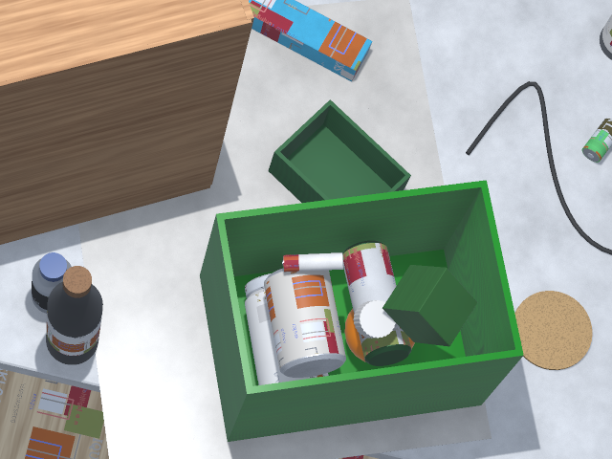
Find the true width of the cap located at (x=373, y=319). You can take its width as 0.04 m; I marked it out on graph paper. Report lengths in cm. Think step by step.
Actual span = 4.0 cm (as stated)
No estimate is needed, so the answer is 4.0 cm.
